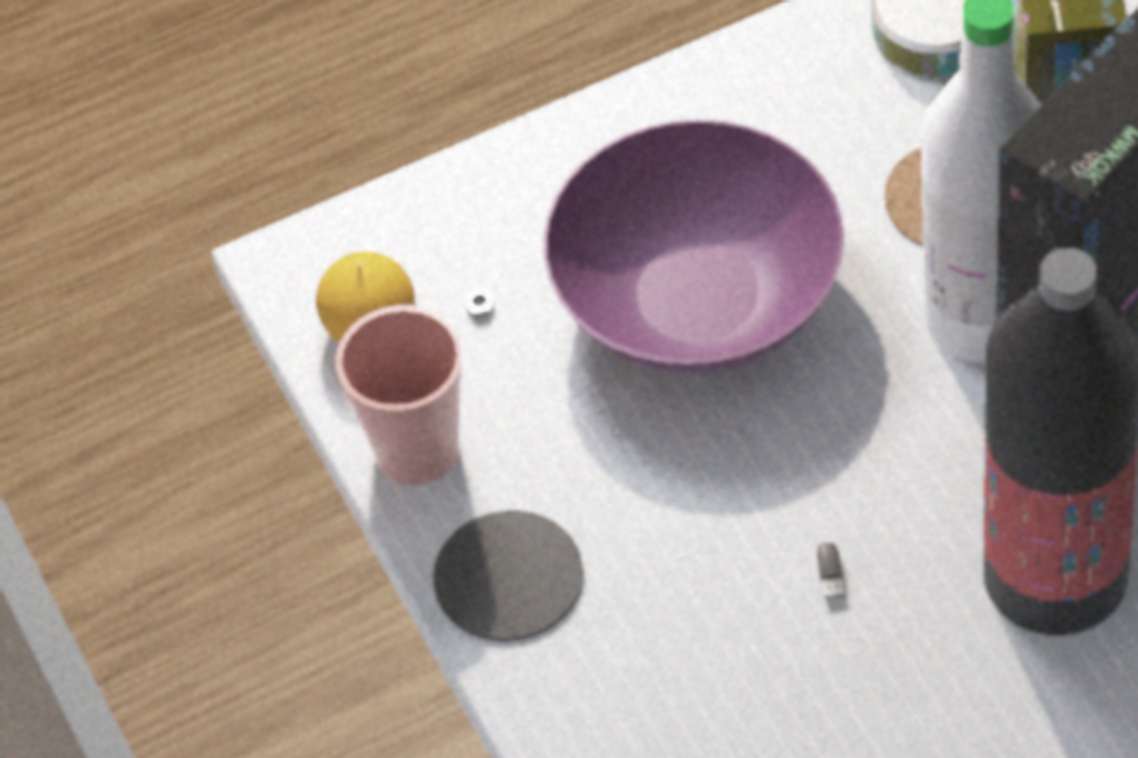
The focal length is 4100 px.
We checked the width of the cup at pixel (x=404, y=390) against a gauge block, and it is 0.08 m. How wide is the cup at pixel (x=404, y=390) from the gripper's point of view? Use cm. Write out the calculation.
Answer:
True span ≈ 8.0 cm, as given
There's nothing to calculate: the width is 8.0 cm.
